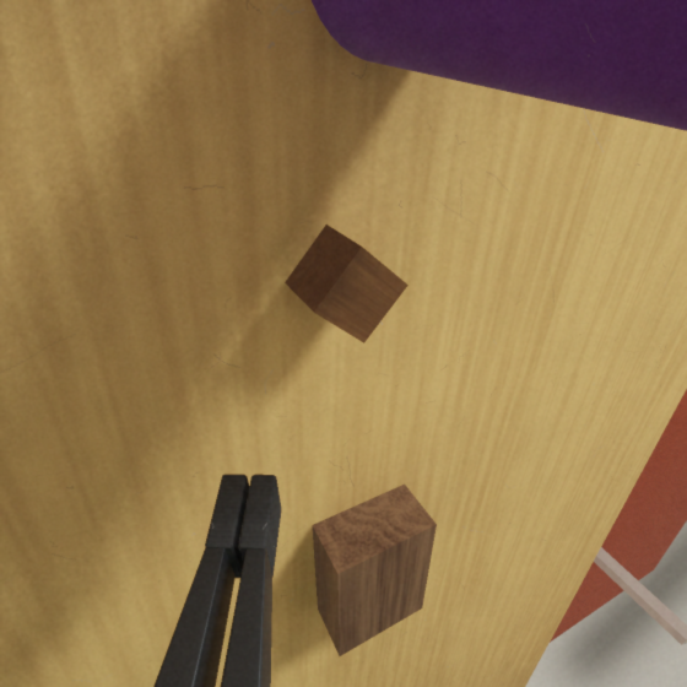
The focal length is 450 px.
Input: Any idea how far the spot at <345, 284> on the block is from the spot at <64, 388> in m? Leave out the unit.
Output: 0.08
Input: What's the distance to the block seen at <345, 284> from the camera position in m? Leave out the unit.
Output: 0.12
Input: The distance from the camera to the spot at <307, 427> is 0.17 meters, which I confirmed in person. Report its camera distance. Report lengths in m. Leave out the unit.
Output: 0.17
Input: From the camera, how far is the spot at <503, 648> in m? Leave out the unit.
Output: 0.45
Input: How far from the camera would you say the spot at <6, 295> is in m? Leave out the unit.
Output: 0.1
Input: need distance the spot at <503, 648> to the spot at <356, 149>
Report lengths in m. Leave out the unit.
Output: 0.51
